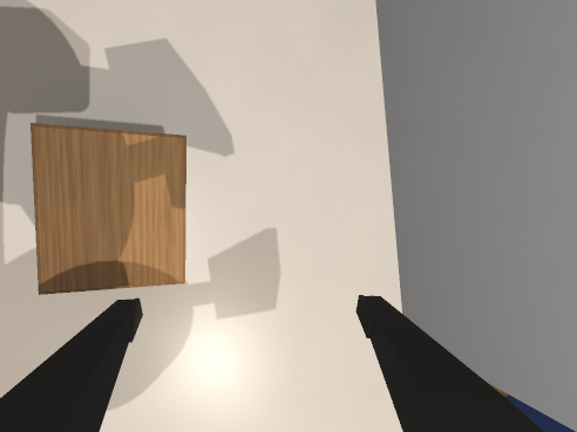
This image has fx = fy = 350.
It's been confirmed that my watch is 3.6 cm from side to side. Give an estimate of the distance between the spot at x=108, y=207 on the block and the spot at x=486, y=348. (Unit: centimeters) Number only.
67.2
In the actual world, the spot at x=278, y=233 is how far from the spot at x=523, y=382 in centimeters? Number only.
56.6
